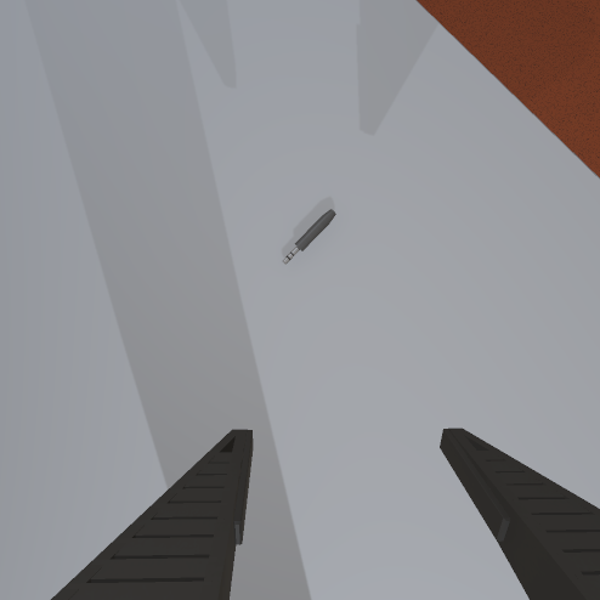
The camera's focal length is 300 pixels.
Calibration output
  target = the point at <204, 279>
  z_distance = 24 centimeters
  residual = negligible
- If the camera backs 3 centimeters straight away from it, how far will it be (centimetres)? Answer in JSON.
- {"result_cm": 27}
